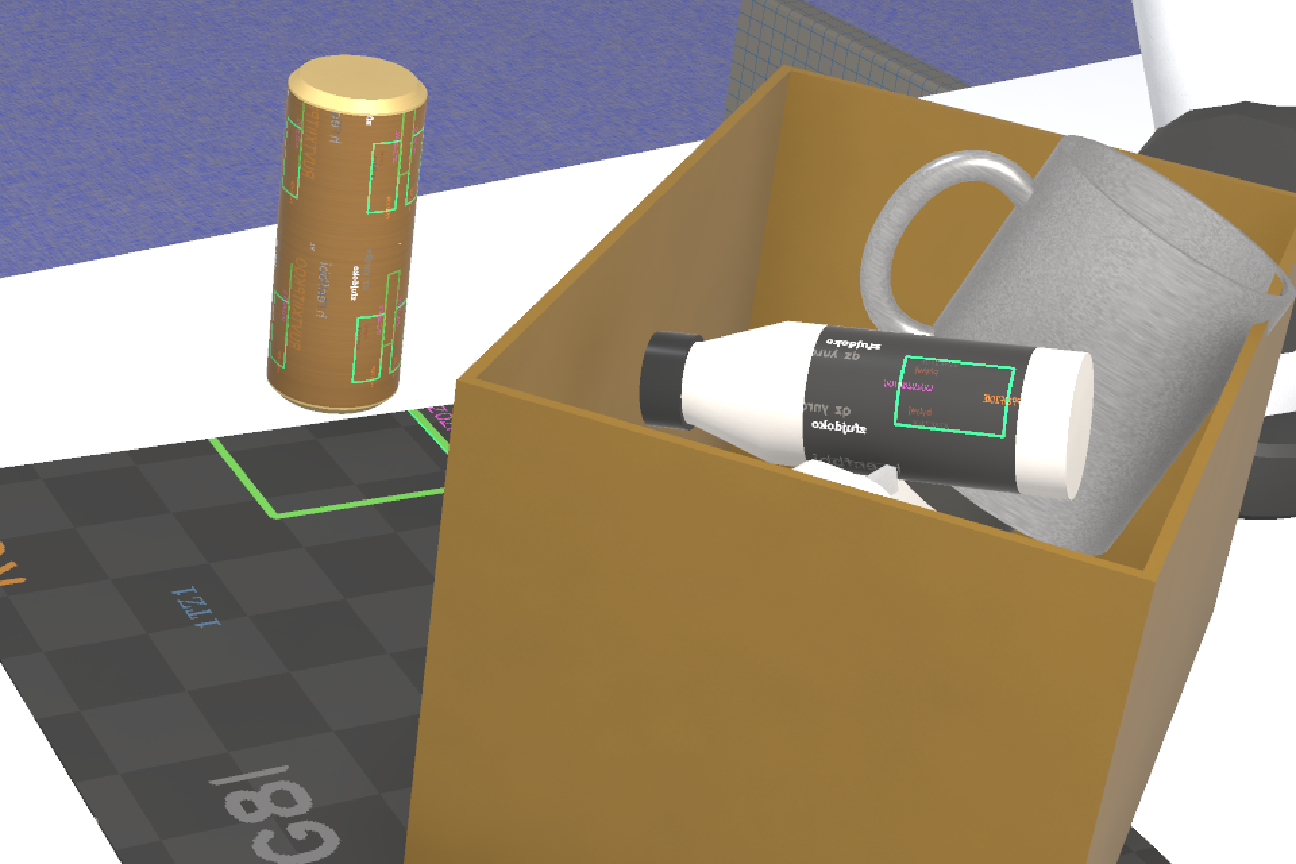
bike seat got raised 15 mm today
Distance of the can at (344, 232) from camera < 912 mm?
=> No.
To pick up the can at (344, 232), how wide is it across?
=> The width across the can at (344, 232) works out to 52 mm.
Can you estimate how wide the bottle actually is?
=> The physical width of the bottle comes out to 44 mm.
